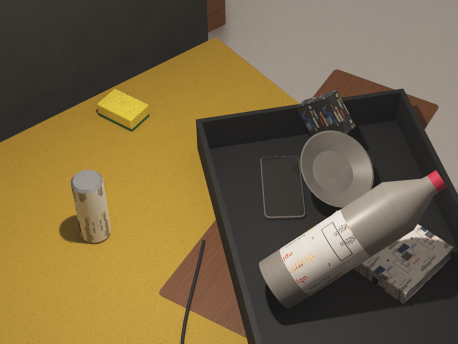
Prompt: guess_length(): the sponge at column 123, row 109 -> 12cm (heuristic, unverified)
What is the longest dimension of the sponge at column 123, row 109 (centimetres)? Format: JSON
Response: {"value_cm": 9}

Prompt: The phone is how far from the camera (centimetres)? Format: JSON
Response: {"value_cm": 166}

